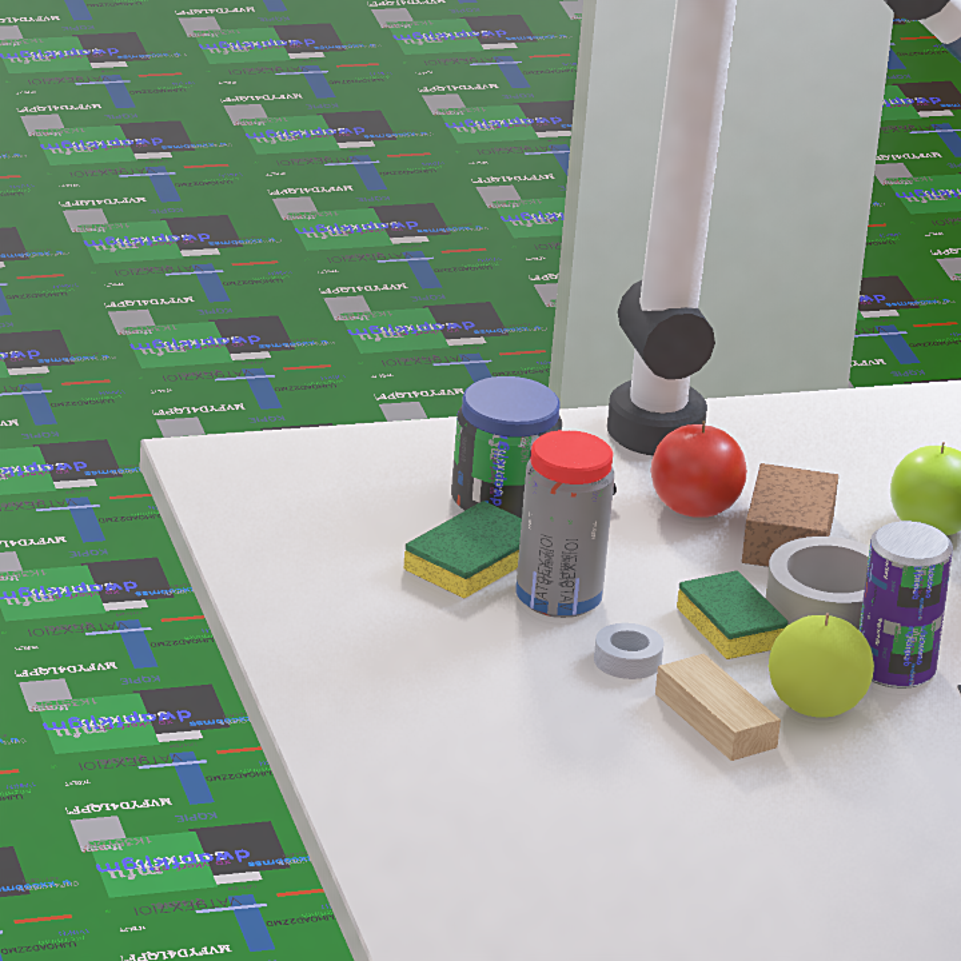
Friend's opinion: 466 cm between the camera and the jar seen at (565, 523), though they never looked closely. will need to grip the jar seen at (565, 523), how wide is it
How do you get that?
Distance from the camera ≈ 421.5 cm
Edge pixels: (523, 520), (609, 527)
Size in the image = √((609 - 523)² + (527 - 520)²) = 86 px
Focal length ≈ 5240 px
True size = distance from the camera · size in the image / focal length = 421.5 · 86 / 5240 = 6.9 cm
